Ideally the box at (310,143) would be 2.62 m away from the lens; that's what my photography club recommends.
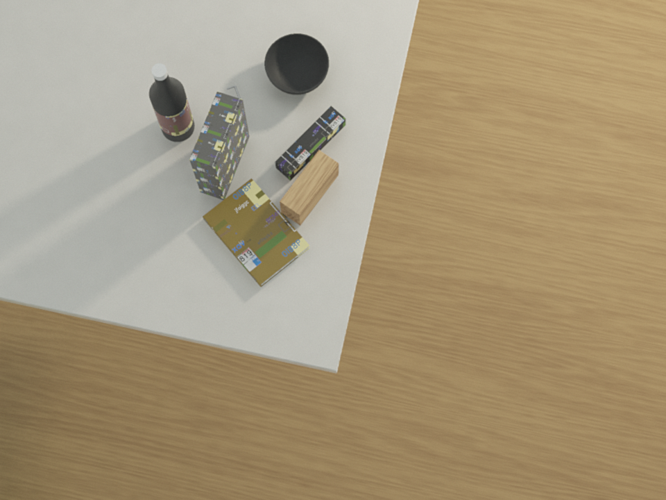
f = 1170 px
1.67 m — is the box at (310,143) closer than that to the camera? No.
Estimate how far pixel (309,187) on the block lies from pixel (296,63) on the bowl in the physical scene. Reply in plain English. They're about 0.34 m apart.
